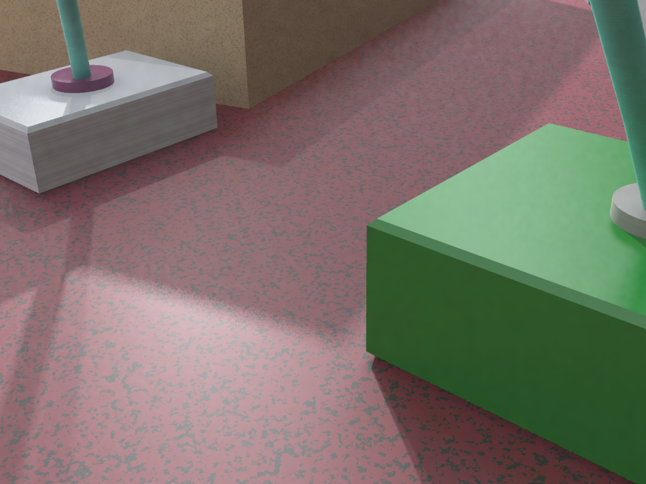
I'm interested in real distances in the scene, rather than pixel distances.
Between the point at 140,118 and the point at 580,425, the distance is 25.7 cm.
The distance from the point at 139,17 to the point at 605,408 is 35.7 cm.
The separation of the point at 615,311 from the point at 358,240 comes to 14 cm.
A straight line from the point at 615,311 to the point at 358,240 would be 14 cm long.
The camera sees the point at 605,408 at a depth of 19.8 cm.
